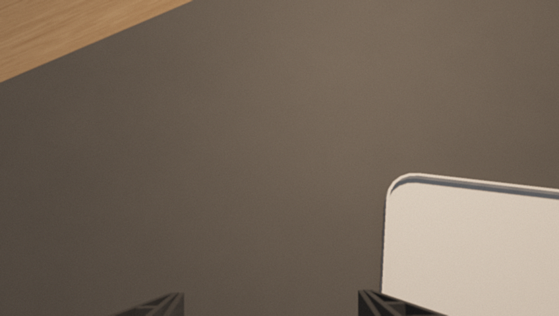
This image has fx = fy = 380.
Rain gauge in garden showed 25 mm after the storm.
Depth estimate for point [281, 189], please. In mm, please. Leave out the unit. 349
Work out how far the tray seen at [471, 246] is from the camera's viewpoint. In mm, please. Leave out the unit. 313
